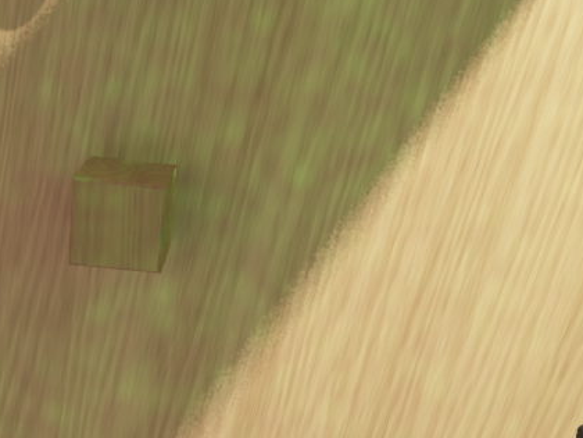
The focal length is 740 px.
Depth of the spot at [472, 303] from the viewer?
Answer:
0.316 meters
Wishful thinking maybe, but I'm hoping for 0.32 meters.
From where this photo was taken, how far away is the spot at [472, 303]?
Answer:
0.316 meters
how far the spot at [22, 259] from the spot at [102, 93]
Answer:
0.078 meters
